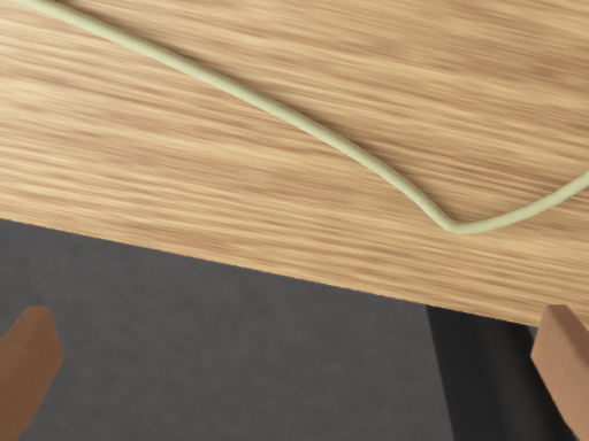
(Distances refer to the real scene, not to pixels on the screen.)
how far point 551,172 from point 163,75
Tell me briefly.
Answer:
About 0.206 m.
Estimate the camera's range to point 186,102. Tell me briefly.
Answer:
Close to 0.282 m.
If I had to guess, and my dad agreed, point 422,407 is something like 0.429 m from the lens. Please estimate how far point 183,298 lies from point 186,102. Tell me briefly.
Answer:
About 1.183 m.
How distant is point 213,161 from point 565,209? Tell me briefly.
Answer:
That's roughly 0.194 m.
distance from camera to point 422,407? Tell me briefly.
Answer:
That's 1.595 m.
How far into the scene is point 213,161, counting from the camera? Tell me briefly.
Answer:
Depth: 0.3 m.
